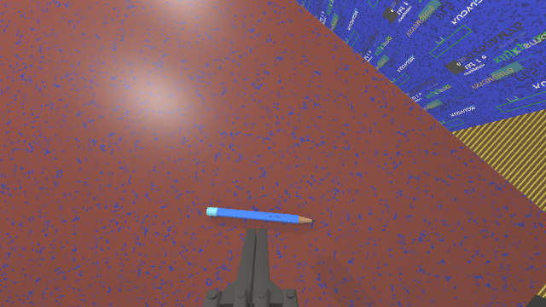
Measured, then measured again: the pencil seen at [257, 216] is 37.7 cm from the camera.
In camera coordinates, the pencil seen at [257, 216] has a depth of 37.7 cm.
